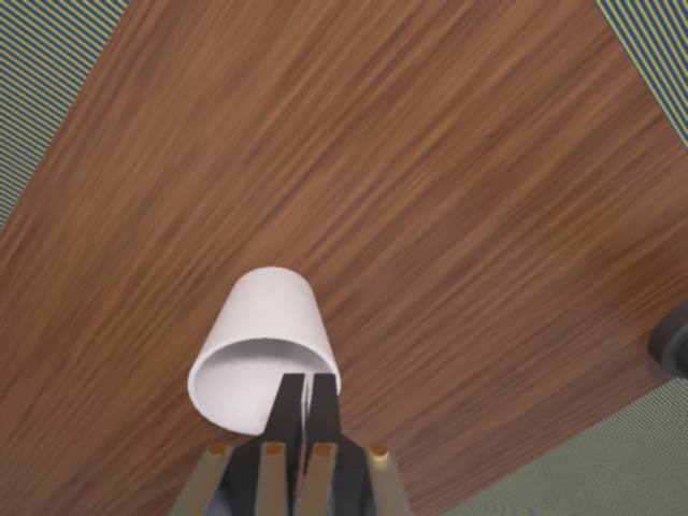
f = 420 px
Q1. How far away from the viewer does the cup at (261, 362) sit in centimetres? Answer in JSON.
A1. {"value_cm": 30.3}

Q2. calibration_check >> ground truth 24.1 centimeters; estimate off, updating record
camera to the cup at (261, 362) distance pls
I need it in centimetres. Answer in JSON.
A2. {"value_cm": 24.1}

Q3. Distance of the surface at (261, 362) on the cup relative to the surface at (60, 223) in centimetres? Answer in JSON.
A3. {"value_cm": 12.5}

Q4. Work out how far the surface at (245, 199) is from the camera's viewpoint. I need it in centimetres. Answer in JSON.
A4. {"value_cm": 21.2}

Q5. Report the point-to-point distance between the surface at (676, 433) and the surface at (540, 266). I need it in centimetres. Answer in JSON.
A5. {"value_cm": 154.6}

